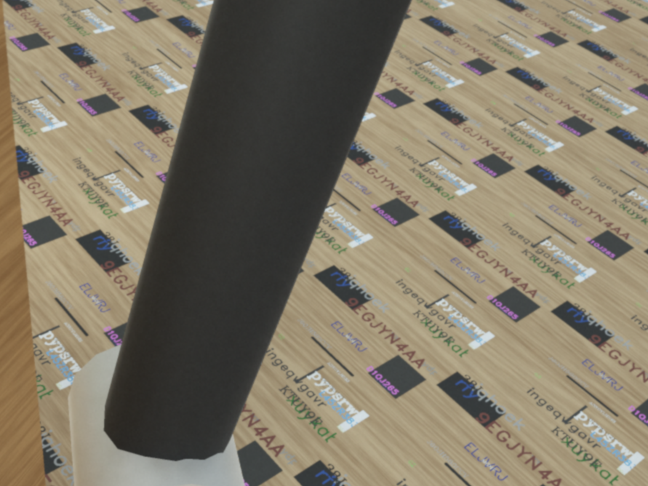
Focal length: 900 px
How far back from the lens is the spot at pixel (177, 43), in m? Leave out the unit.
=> 1.129
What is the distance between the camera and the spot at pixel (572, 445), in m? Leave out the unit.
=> 0.735
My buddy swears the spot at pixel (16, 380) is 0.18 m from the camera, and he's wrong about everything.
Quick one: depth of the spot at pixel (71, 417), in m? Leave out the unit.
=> 0.499
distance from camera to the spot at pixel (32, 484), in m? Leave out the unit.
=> 0.296
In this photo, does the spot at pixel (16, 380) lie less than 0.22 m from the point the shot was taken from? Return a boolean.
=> False
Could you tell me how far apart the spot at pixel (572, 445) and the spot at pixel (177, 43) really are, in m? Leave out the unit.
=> 0.687
